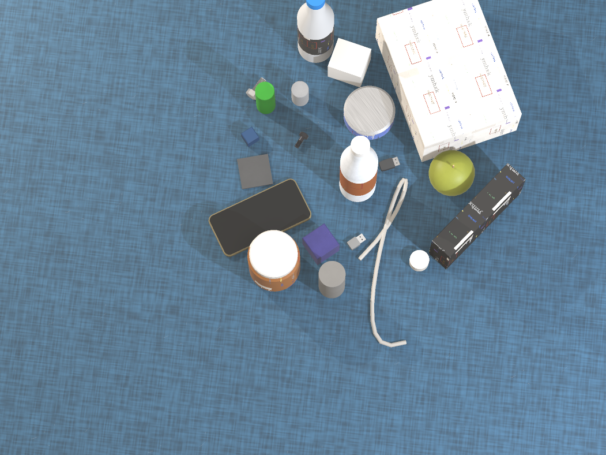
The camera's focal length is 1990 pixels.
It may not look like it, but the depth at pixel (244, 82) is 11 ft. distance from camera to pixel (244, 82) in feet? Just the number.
11
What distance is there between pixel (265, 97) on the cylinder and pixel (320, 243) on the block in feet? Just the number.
0.8
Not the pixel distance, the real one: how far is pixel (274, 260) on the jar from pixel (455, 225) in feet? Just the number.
1
